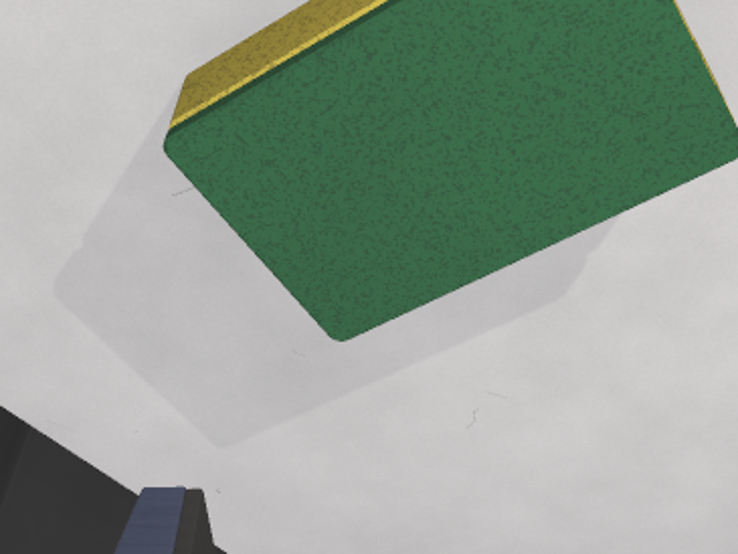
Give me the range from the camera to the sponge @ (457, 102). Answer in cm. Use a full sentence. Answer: Seen from the camera, the sponge @ (457, 102) lies at a depth of 22.6 cm.
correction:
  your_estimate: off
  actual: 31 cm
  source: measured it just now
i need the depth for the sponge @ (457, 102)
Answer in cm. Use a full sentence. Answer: The distance between the lens and the sponge @ (457, 102) is 31 cm.
